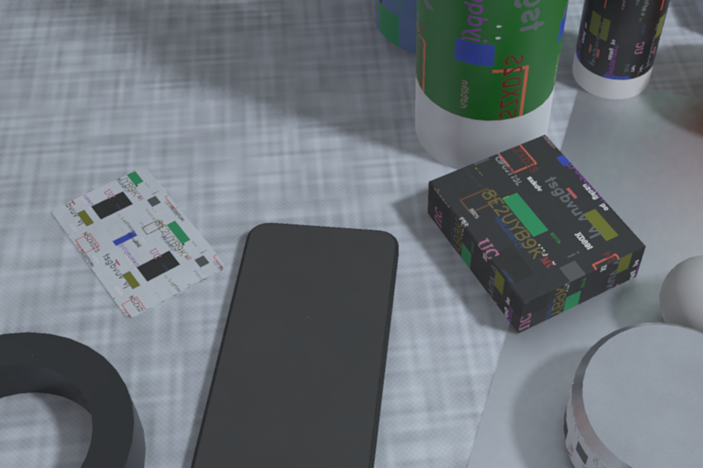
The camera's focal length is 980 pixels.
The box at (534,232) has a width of 7.7 centimetres.
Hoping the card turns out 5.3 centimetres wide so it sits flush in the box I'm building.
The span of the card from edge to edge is 5.4 centimetres.
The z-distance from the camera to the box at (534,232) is 48.2 centimetres.
